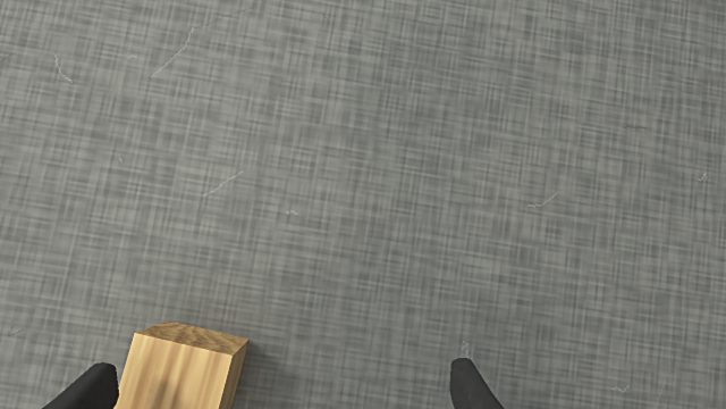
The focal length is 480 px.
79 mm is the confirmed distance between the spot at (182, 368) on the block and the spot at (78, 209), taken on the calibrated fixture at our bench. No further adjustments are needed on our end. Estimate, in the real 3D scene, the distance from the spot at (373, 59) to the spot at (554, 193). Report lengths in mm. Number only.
92
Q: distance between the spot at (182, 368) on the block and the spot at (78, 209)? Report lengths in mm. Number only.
79
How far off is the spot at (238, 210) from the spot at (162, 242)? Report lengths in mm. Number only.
31
